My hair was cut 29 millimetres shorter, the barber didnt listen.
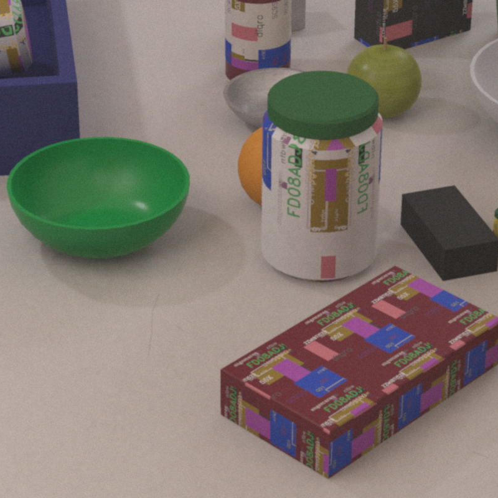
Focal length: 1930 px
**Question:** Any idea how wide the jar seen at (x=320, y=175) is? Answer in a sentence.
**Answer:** In reality, the jar seen at (x=320, y=175) is 79 millimetres wide.

